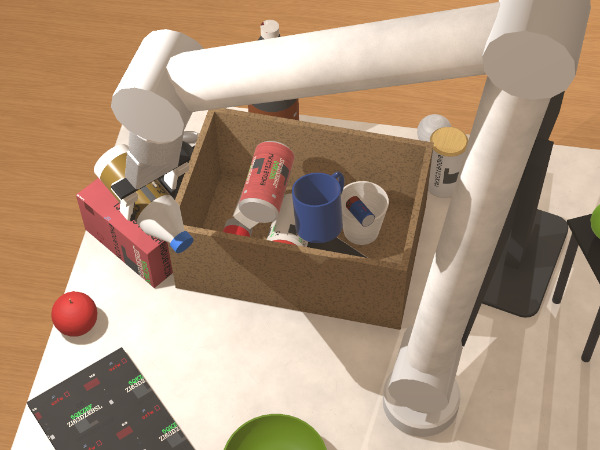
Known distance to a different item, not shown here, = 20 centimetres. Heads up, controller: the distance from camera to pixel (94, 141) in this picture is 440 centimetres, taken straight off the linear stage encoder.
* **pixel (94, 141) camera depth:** 440 centimetres
